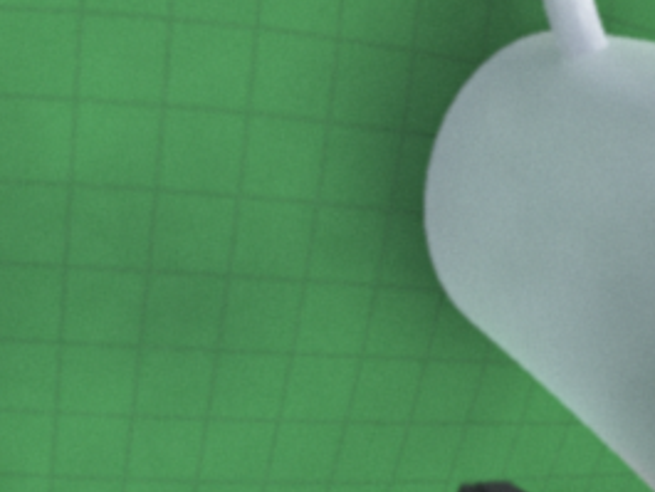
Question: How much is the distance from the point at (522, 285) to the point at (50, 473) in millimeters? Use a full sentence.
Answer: Taking depth into account, the point at (522, 285) and the point at (50, 473) are 109 millimetres apart.

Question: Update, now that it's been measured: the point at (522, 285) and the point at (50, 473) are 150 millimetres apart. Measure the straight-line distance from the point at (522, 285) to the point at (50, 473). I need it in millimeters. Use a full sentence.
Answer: Taking depth into account, the point at (522, 285) and the point at (50, 473) are 150 millimetres apart.

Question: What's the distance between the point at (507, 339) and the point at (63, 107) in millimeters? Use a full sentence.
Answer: The point at (507, 339) and the point at (63, 107) are 134 millimetres apart.

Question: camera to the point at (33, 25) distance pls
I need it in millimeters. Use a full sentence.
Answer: The z-distance from the camera to the point at (33, 25) is 185 millimetres.

